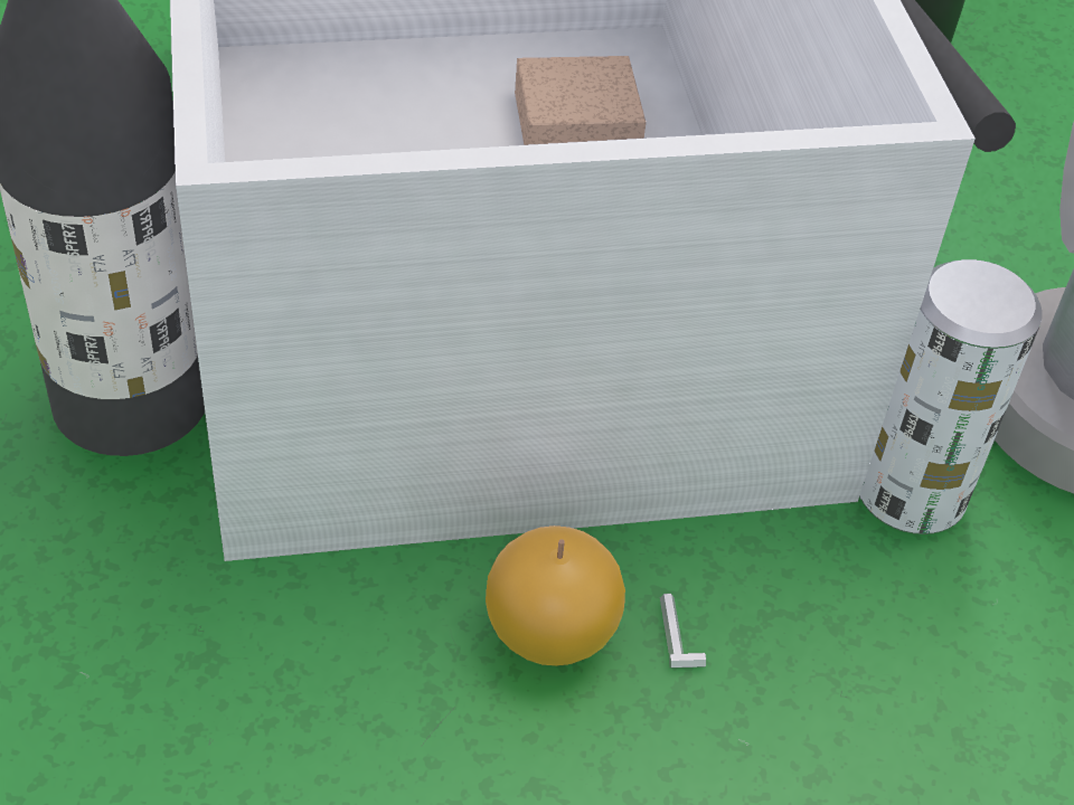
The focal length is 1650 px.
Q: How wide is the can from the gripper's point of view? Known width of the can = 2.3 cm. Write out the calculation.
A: Actual size ~ 2.3 cm (given)
No estimate is needed, so the answer is 2.3 cm.
